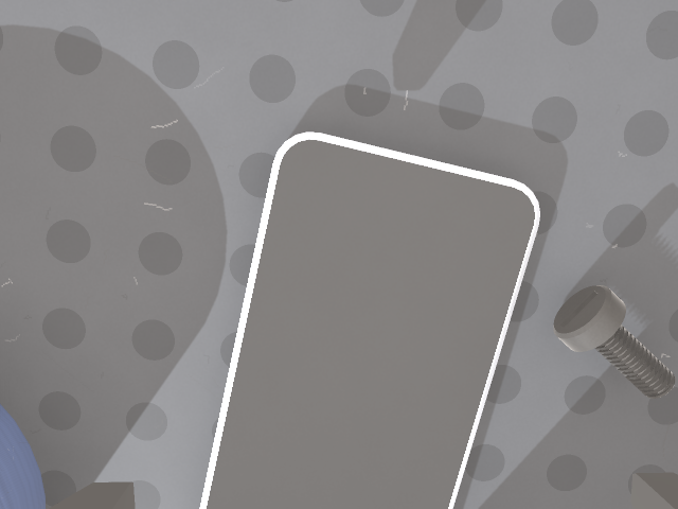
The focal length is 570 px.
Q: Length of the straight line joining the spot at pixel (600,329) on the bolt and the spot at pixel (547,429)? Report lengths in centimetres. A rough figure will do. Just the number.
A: 4
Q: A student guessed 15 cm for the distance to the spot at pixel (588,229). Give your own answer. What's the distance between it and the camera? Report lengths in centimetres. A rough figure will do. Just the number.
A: 16
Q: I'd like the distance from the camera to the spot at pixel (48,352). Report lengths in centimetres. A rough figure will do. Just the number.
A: 17
